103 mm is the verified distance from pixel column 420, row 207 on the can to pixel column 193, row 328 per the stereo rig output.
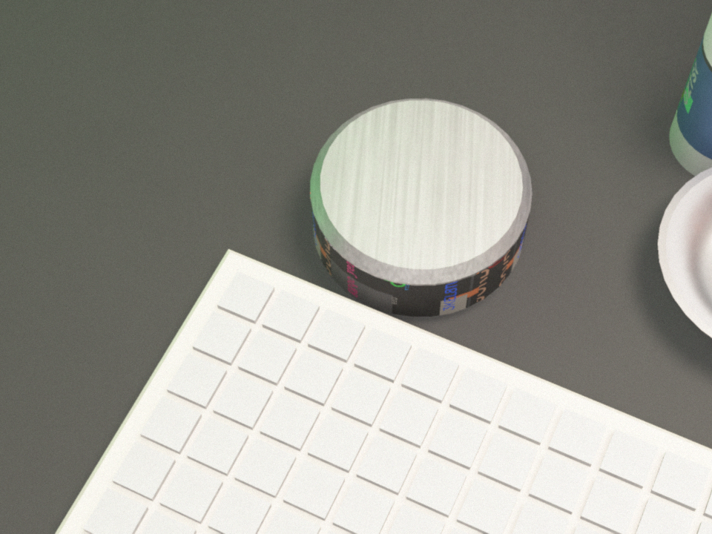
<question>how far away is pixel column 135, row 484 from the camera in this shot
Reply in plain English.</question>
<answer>The depth is 448 mm.</answer>
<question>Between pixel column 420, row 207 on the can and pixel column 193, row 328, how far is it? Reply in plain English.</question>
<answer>It's 103 mm, as stated.</answer>
